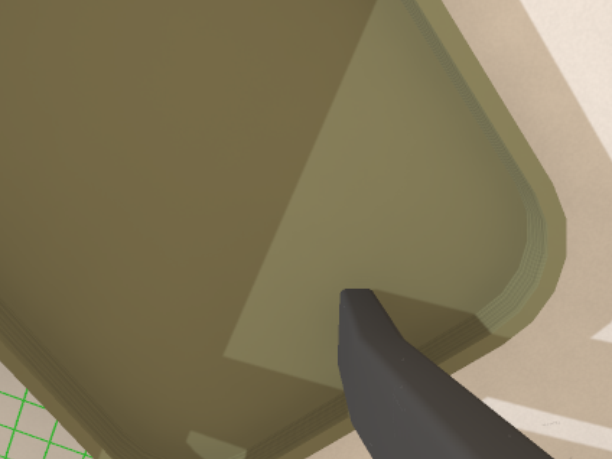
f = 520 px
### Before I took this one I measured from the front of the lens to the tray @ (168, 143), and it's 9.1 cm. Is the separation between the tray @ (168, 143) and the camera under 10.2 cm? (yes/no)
Yes.

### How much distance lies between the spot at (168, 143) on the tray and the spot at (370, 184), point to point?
Approximately 3.7 cm.

